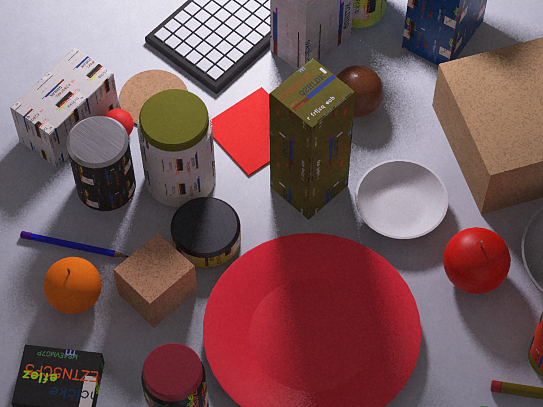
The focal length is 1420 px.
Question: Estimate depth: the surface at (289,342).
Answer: 5.5 ft

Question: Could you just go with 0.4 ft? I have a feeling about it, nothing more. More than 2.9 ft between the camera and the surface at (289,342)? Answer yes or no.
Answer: yes

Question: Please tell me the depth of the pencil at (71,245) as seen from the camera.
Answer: 5.7 ft

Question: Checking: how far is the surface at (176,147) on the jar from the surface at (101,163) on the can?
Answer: 0.3 ft

